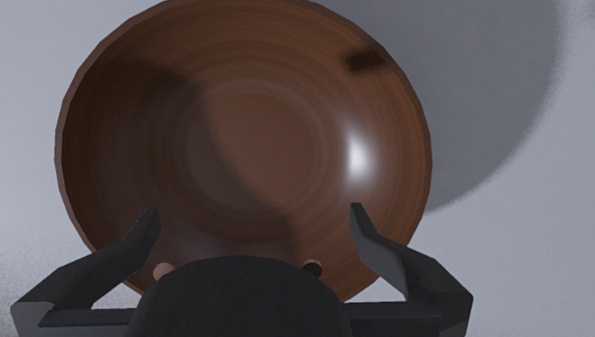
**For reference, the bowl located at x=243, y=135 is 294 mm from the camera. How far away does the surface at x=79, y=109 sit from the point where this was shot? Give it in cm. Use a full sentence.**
The range from the camera to the surface at x=79, y=109 is 23.1 cm.

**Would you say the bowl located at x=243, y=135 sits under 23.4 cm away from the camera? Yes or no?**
No

